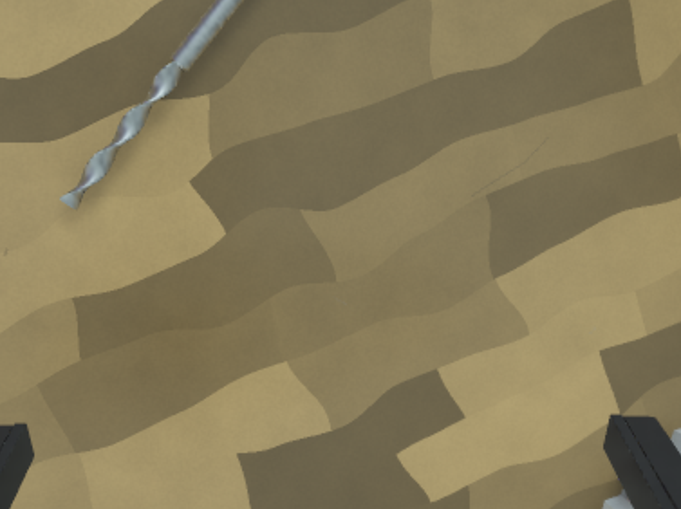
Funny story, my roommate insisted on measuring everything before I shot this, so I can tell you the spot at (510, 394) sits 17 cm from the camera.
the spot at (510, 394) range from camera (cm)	17
